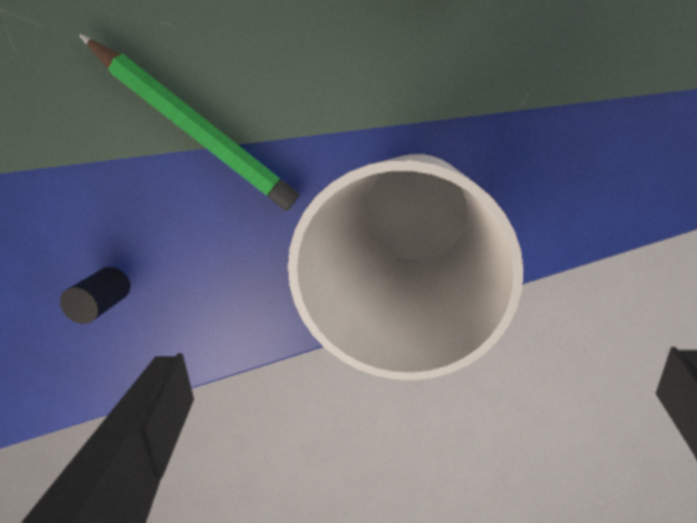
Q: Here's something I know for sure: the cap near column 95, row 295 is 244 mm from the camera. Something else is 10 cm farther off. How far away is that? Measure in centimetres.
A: 34.4 cm
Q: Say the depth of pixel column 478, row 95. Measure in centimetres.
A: approximately 21 cm
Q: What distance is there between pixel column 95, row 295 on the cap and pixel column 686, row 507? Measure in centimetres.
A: approximately 100.5 cm
